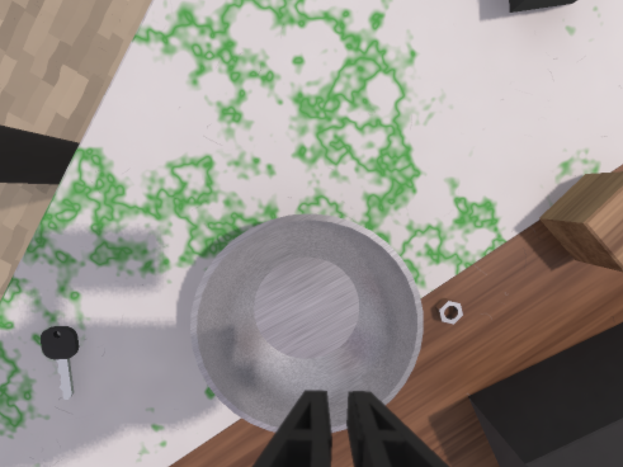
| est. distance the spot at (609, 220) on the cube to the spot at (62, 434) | 32.4 centimeters |
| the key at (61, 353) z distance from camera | 20.9 centimeters |
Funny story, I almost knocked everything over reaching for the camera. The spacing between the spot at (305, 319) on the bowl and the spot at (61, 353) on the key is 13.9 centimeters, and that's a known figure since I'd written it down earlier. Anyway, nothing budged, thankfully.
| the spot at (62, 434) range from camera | 21.8 centimeters |
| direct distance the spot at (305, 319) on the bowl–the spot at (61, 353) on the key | 13.9 centimeters |
